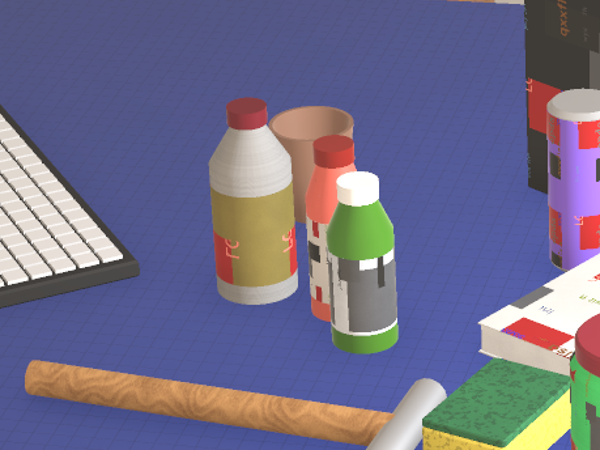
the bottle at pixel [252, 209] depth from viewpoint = 7.9 ft
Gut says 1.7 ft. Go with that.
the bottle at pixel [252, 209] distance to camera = 7.9 ft
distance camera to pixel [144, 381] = 7.5 ft
